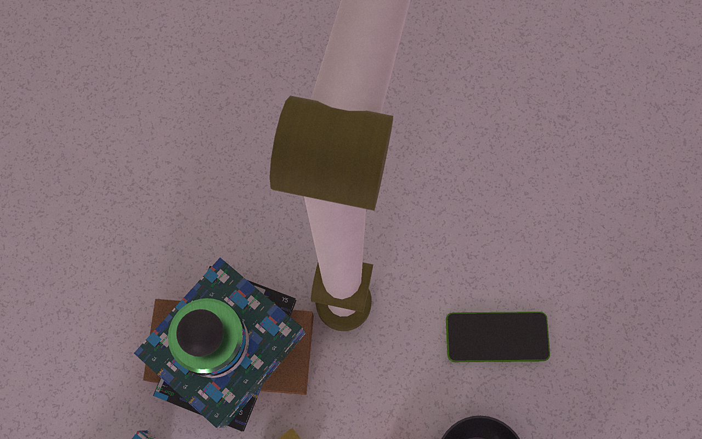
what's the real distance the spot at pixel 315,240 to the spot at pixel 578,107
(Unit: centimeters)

66 cm or so.

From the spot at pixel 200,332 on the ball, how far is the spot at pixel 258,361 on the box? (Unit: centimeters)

The distance is about 13.2 cm.

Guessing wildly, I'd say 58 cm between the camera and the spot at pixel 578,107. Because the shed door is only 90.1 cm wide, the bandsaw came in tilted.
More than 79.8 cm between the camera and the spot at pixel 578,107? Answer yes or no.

yes

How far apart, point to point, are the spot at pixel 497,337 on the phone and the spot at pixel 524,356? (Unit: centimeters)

4.5 cm or so.

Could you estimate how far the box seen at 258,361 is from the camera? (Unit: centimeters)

Somewhere near 90.7 cm.

